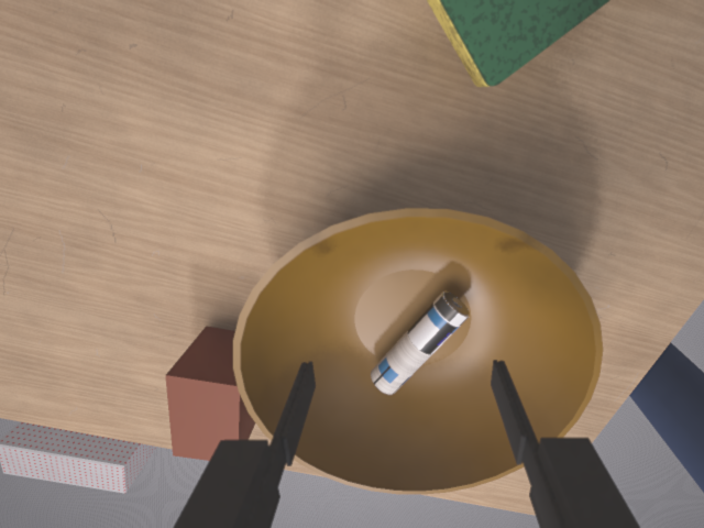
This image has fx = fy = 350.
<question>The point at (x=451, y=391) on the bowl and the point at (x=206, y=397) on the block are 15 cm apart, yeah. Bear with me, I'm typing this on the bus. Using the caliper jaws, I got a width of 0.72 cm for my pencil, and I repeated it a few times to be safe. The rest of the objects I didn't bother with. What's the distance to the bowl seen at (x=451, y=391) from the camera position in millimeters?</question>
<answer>232 mm</answer>
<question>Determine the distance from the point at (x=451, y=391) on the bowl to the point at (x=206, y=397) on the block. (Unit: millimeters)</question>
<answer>150 mm</answer>
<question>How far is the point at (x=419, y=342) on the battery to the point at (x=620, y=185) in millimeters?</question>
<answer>141 mm</answer>
